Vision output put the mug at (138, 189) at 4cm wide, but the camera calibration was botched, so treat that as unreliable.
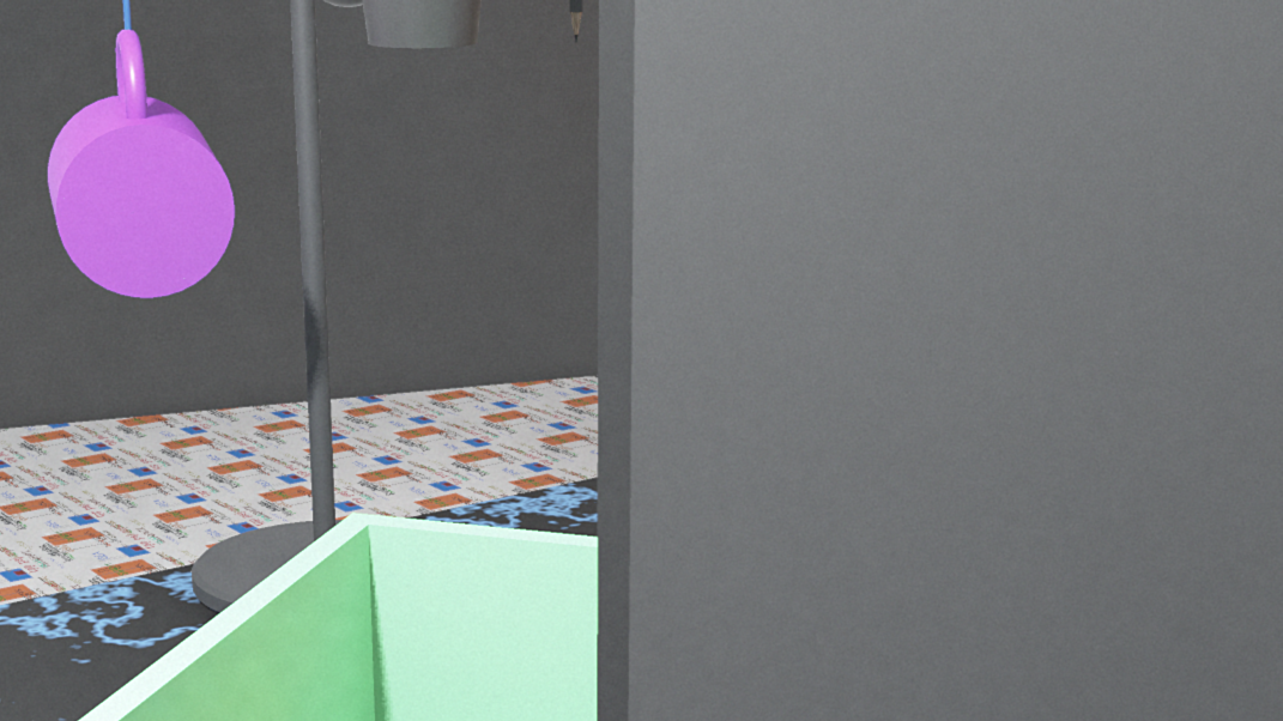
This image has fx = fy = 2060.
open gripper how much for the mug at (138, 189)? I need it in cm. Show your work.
Depth ≈ 96.2 cm
Edges: (57, 223), (198, 130)
Apparent span = √((198 - 57)² + (223 - 130)²) = 169 px
Actual span = depth · apparent span / focal length = 96.2 · 169 / 2060 = 7.9 cm
